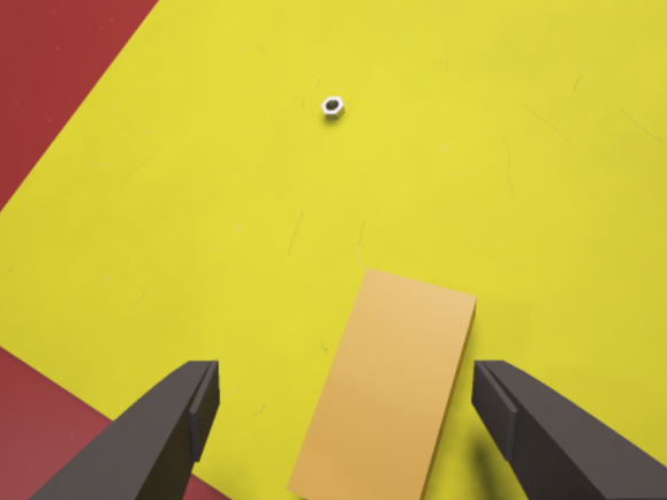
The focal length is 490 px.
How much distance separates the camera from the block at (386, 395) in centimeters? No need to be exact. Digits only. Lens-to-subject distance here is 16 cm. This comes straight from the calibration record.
16
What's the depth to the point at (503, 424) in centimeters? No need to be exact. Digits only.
13
